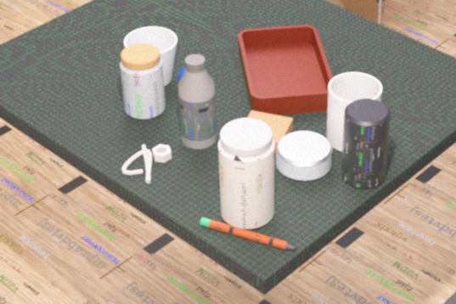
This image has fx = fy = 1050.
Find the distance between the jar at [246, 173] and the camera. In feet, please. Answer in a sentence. The jar at [246, 173] sits about 4.6 ft away.
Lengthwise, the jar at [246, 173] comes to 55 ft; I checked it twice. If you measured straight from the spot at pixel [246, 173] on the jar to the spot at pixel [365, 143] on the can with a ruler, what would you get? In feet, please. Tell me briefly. Estimated: 0.6 ft.
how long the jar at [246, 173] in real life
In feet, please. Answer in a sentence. Roughly 0.5 ft. The 55 ft figure must have the wrong number or unit.
